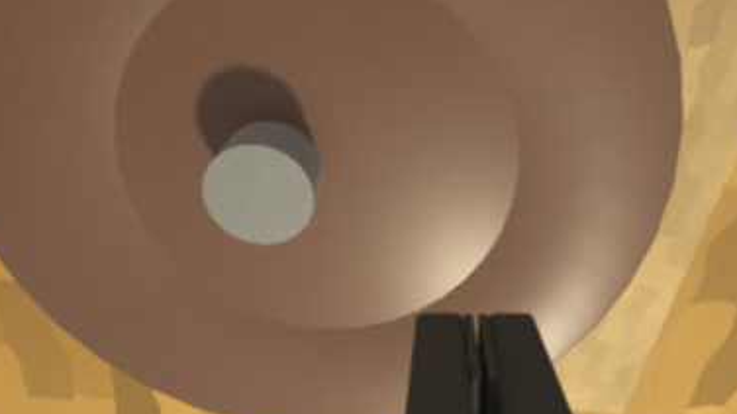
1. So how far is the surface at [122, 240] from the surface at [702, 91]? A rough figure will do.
23 cm
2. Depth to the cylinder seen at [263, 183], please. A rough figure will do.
20 cm
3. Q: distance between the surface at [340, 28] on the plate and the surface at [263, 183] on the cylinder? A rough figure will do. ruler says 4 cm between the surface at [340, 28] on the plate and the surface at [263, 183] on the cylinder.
4 cm
